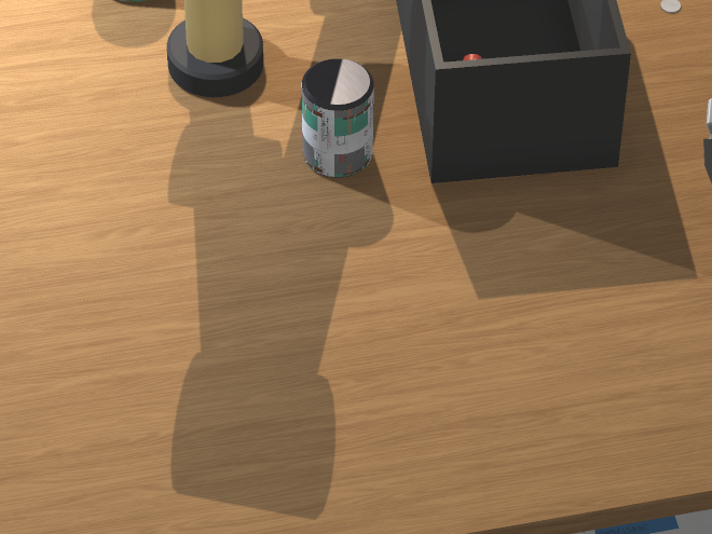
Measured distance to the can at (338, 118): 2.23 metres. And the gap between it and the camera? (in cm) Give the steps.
Depth = 223.0 cm (your figure)
So the depth is 223.0 cm.
